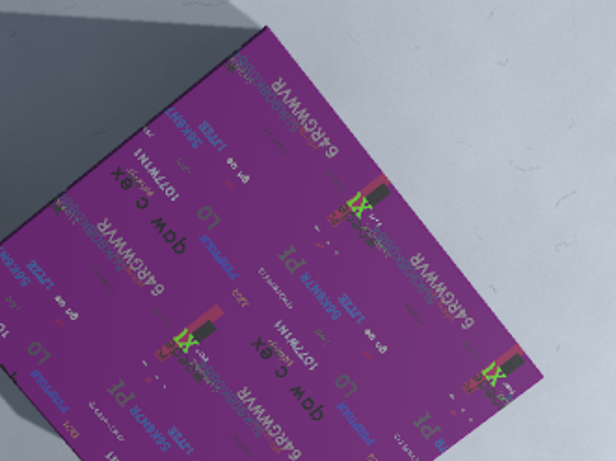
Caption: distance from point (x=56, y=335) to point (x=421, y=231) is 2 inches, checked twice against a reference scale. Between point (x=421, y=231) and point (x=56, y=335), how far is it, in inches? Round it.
2 inches
